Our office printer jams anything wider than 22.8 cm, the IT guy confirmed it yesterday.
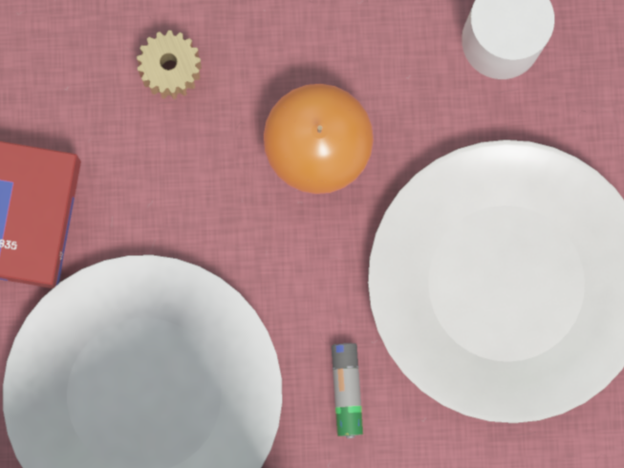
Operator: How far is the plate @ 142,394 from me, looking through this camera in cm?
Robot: 117 cm
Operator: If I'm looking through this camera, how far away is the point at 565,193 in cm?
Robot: 117.9 cm
